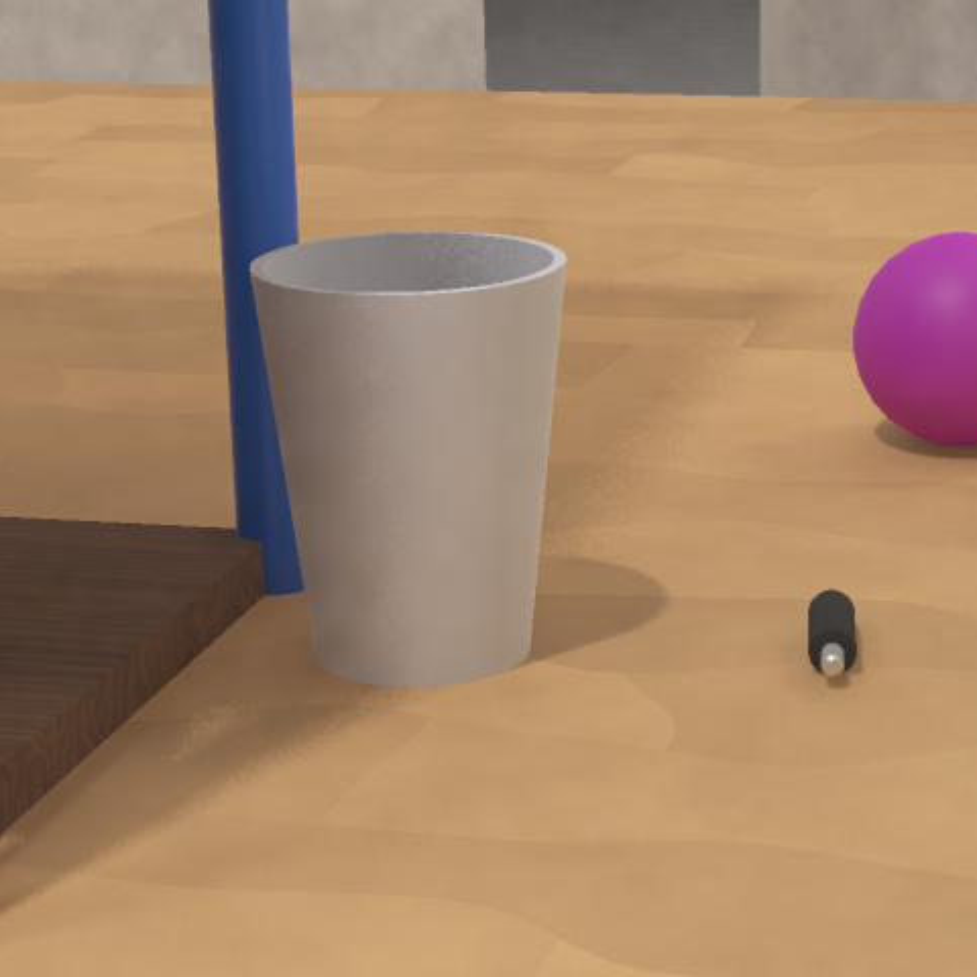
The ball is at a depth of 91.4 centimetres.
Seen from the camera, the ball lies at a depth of 91.4 centimetres.
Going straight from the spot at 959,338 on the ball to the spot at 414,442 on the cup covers 24.9 centimetres.
